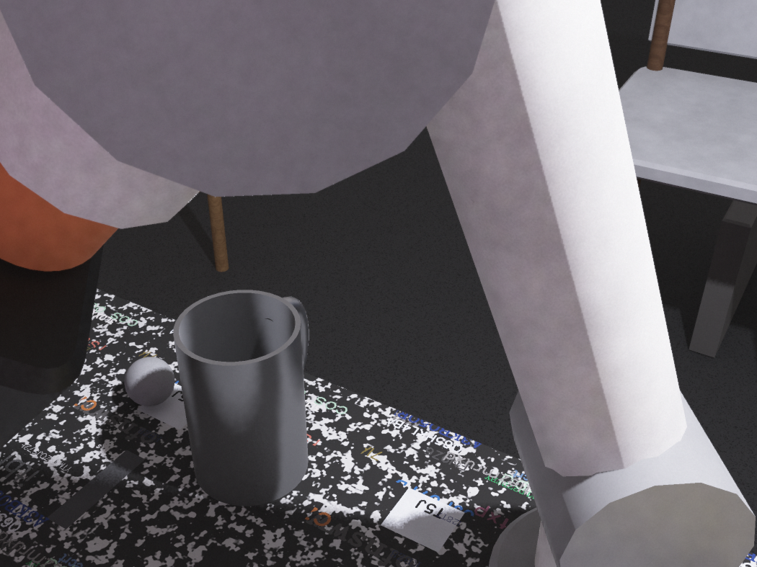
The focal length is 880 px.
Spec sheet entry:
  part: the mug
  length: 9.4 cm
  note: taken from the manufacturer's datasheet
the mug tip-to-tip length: 9.4 cm.
